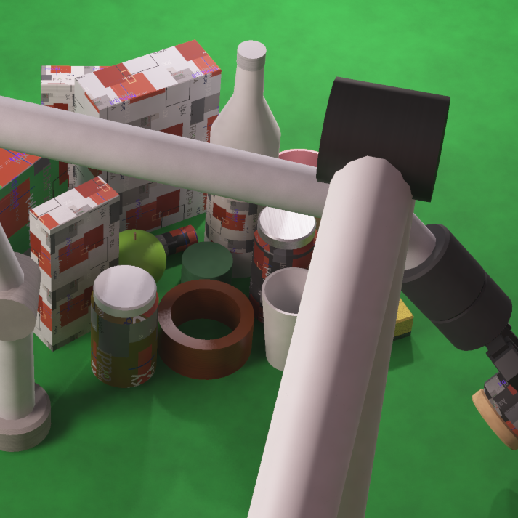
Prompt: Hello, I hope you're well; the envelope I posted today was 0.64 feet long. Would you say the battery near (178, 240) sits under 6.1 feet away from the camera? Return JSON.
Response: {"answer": false}

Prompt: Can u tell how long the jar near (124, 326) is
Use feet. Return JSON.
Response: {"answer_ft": 0.4}

